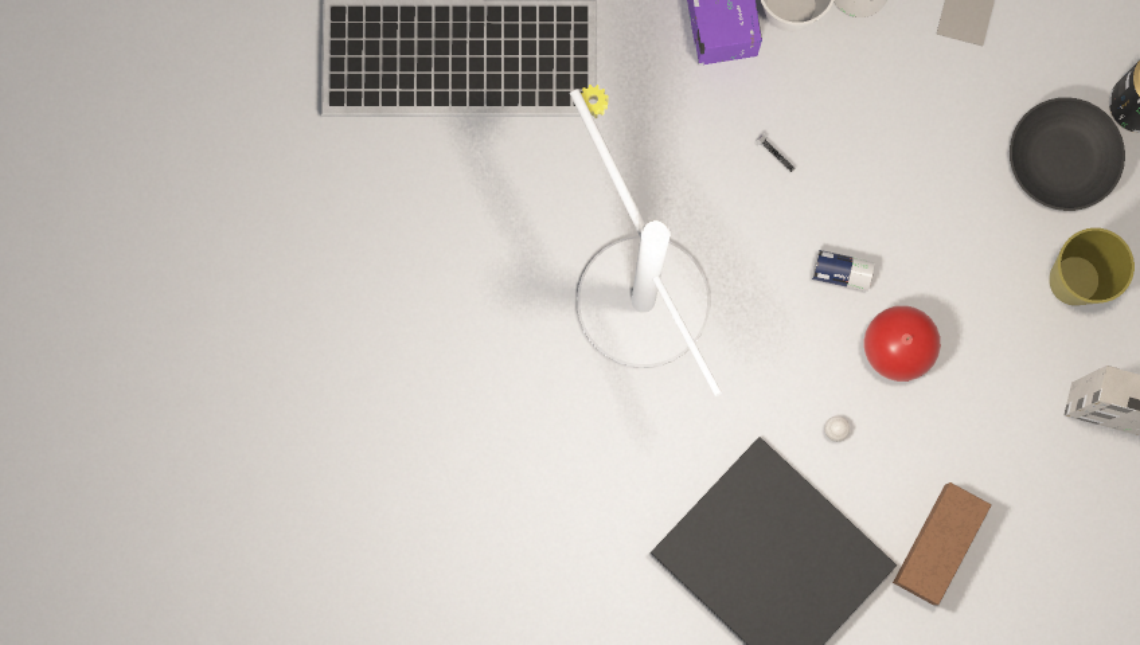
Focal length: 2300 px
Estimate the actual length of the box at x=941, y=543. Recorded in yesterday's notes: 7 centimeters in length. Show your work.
Actual size = 7.0 cm (as stated)
There's nothing to calculate: the length is 7.0 cm.
